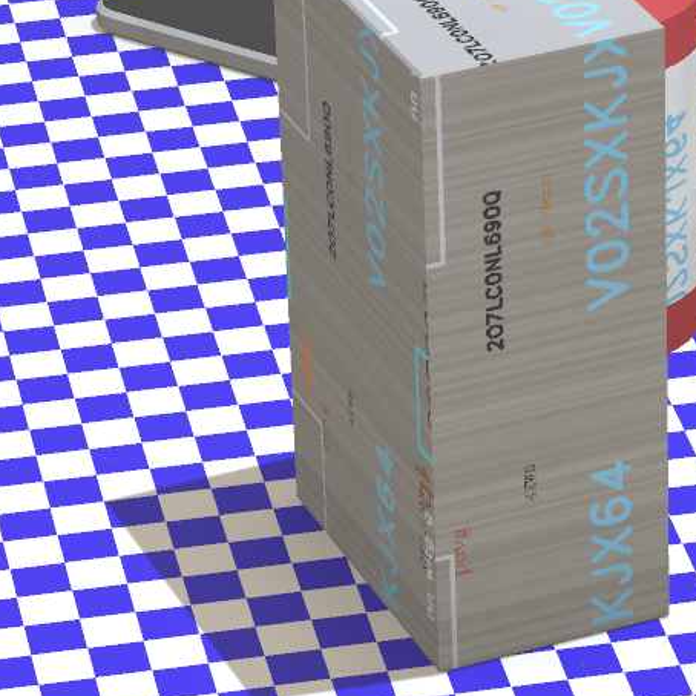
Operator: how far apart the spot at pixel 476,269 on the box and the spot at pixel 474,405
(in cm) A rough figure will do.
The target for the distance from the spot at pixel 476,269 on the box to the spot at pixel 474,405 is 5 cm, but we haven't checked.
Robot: 4 cm
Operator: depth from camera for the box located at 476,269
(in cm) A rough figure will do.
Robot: Looks like 128 cm.
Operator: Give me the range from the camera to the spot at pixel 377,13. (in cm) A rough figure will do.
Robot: 128 cm from the camera.
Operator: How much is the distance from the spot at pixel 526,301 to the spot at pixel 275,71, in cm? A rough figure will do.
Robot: Roughly 35 cm.
